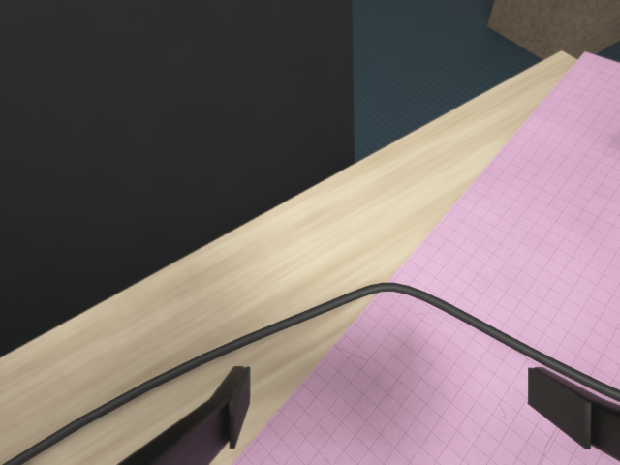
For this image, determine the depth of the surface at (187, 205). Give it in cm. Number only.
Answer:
68.8
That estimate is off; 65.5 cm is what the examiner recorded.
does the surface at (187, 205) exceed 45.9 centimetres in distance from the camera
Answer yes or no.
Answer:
Yes.
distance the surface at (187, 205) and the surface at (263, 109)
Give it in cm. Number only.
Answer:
21.4
